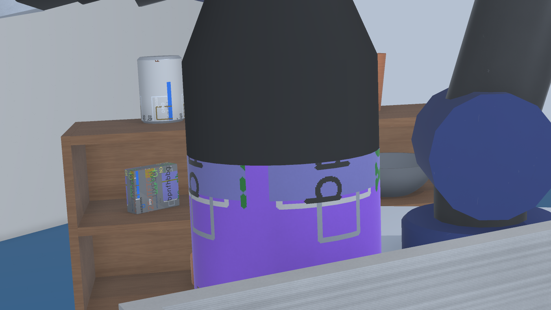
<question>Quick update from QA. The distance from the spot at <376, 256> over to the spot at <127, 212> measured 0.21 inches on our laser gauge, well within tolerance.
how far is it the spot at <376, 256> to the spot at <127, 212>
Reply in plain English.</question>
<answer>I think there's been a mix-up: it looks like 42 inches, not 0.21 inches.</answer>
